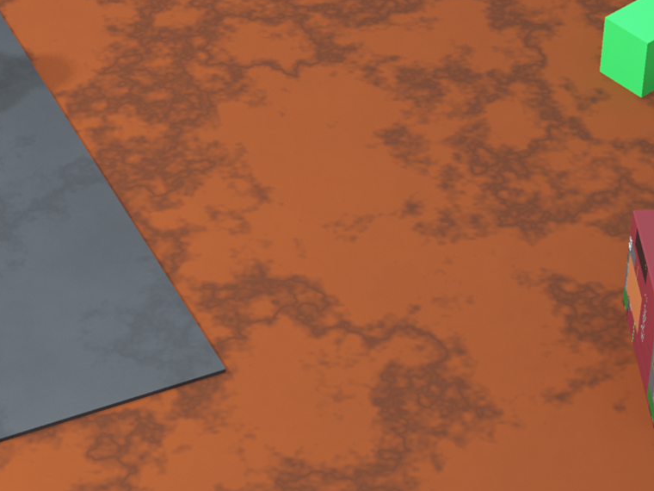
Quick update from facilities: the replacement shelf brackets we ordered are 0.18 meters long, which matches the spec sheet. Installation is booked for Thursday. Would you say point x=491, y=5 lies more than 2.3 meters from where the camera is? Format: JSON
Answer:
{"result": false}
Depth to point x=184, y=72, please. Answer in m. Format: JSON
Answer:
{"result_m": 1.6}
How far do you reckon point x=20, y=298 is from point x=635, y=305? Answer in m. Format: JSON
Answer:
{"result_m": 0.3}
